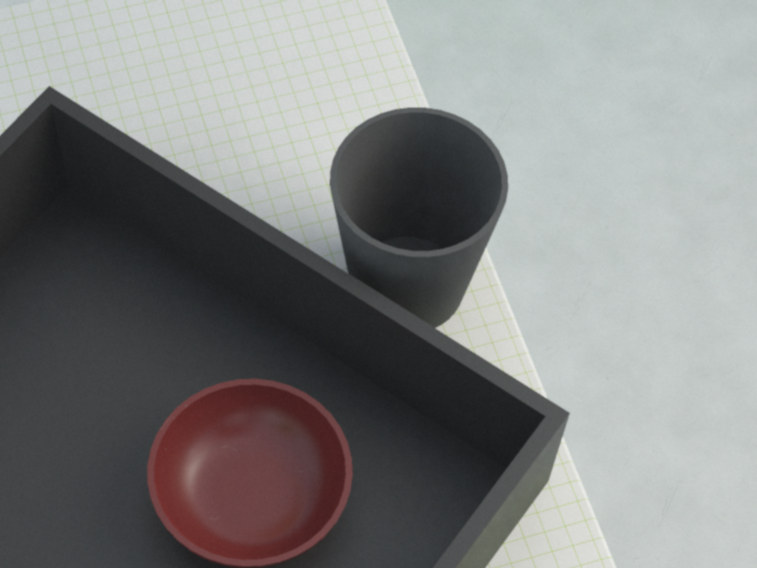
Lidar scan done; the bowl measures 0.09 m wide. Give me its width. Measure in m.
0.09 m
